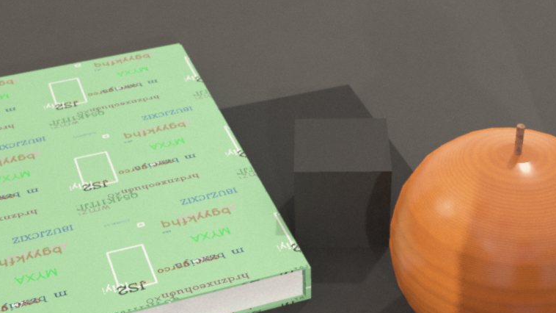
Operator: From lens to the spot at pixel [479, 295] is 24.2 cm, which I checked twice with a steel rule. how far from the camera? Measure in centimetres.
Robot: 24.2 cm
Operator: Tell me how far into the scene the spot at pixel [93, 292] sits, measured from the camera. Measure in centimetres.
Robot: 27.7 cm
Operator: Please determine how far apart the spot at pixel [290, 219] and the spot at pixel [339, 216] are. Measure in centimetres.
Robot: 2.3 cm
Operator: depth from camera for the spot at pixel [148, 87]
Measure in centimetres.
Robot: 36.3 cm
